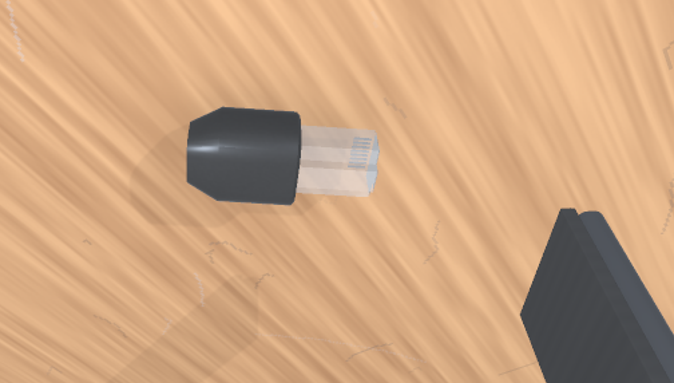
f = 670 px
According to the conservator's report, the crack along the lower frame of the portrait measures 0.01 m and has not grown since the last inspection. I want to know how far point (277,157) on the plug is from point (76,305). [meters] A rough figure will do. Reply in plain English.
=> Estimated: 0.08 m.
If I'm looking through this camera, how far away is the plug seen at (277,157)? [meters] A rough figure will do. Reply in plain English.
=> Close to 0.12 m.
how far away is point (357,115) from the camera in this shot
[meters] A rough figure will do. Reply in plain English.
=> Roughly 0.13 m.
